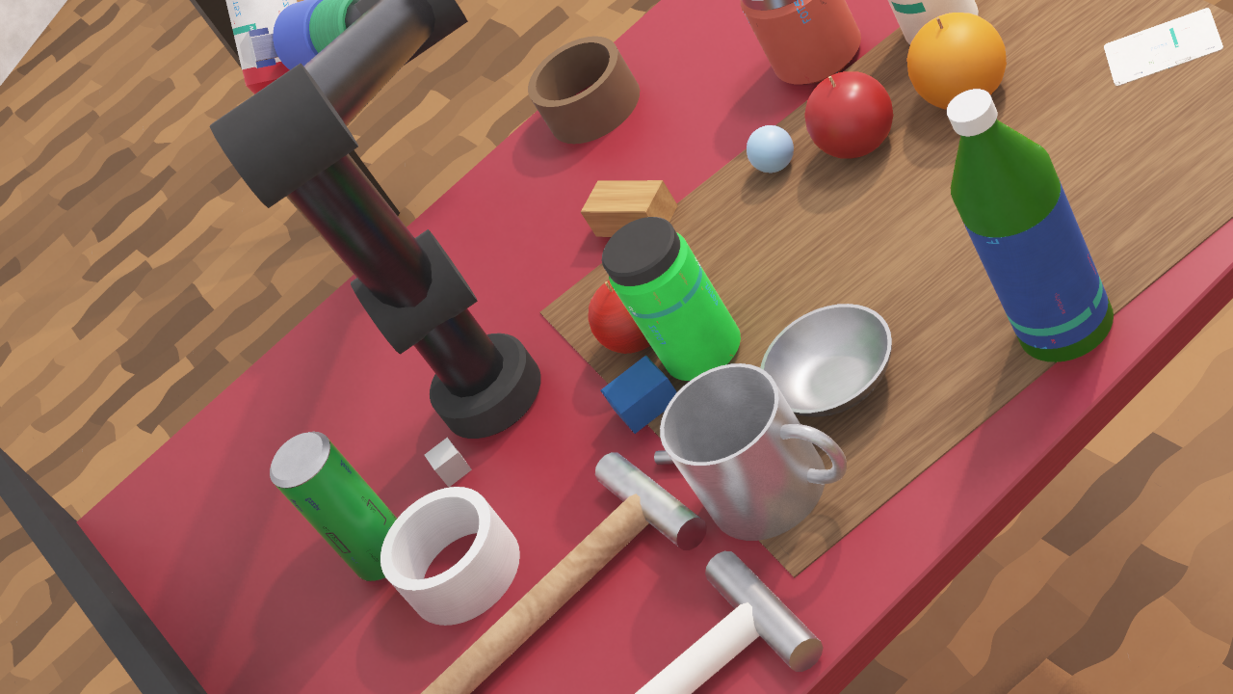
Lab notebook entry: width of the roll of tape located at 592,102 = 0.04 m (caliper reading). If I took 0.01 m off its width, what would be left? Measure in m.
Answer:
0.03 m
